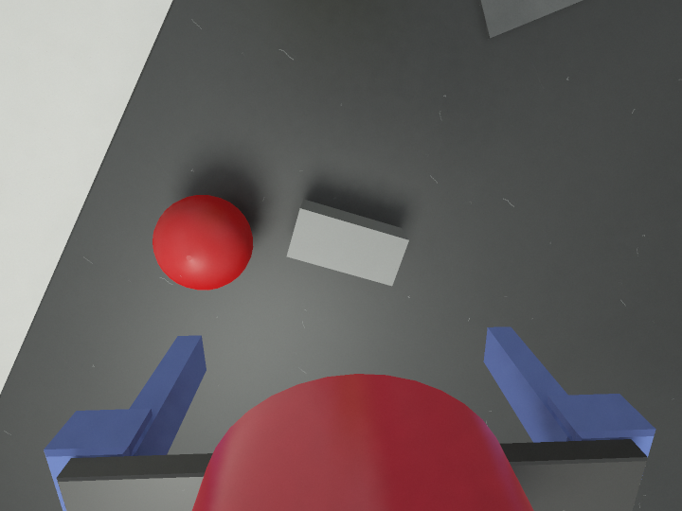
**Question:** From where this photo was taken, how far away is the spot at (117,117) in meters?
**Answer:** approx. 1.035 metres

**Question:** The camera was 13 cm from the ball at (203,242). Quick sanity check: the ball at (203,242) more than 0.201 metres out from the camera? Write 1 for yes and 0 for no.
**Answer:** 0

